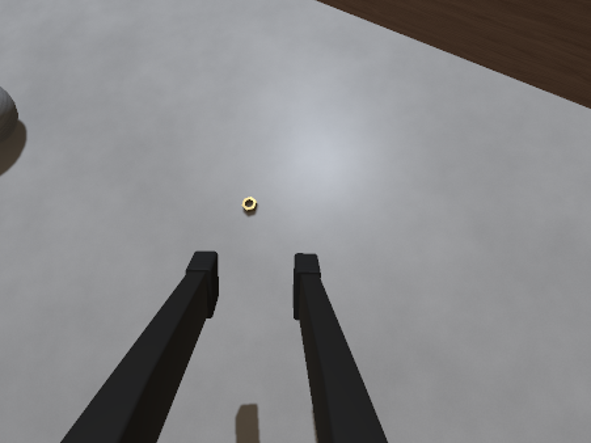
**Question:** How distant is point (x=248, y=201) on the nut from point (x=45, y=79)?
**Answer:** 24.3 cm

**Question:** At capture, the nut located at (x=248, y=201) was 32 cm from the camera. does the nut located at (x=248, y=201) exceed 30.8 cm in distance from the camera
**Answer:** yes

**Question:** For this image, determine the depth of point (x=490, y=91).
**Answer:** 33.7 cm

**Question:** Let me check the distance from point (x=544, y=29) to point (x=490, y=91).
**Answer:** 127.4 cm

